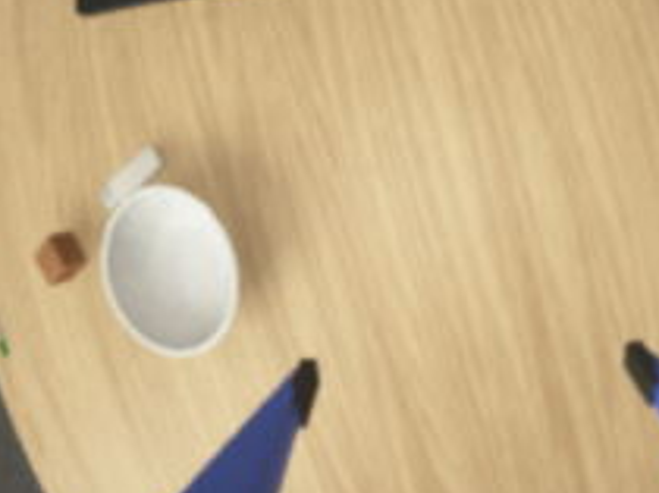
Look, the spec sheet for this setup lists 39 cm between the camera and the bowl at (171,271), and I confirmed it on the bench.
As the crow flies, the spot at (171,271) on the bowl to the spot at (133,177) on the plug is 7.4 cm.
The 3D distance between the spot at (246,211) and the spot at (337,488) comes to 21.4 cm.
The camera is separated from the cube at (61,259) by 39.7 cm.
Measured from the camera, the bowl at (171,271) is 39 cm away.
